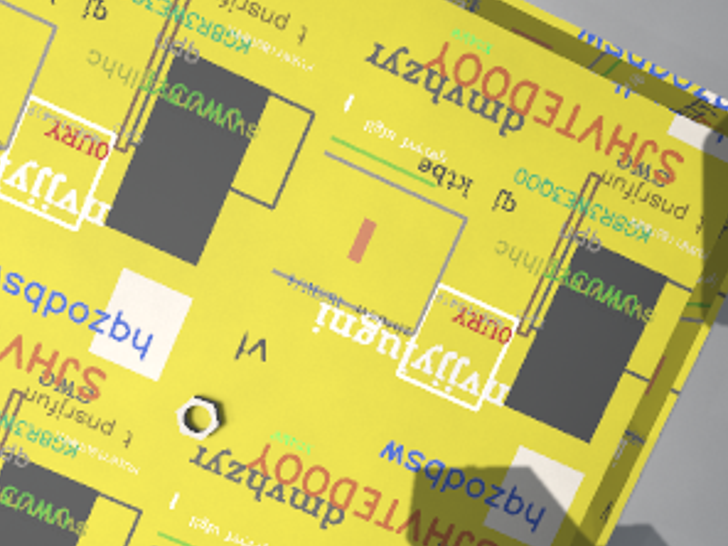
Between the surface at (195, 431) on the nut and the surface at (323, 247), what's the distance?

2.2 in.

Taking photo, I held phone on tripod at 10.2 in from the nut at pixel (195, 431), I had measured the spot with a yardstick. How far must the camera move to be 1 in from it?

9.2 in.

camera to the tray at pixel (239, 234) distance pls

10.4 in.

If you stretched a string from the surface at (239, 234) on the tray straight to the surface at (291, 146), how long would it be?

1.1 in.

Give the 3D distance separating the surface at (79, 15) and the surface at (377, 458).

5.5 in.

